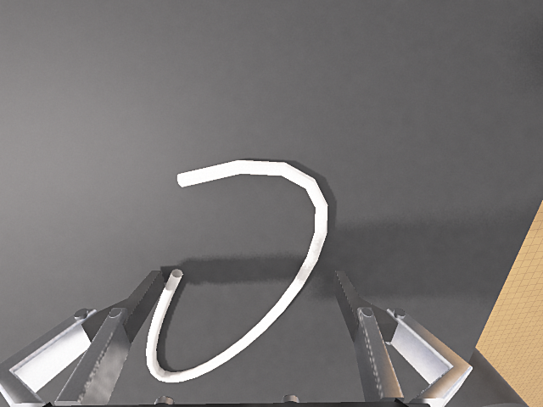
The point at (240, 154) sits 10 centimeters from the camera.
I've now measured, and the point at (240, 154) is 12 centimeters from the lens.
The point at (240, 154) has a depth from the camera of 12 centimeters.
